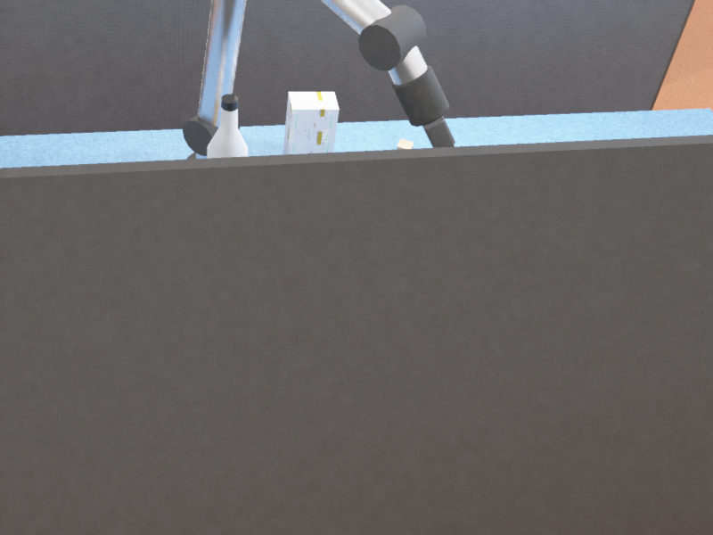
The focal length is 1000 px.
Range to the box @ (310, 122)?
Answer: The camera is 2.07 m from the box @ (310, 122).
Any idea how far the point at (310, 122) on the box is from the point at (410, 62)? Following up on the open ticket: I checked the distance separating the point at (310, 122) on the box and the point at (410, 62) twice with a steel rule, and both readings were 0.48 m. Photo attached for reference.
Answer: 0.48 m
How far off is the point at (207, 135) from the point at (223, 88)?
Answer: It comes to 0.11 m.
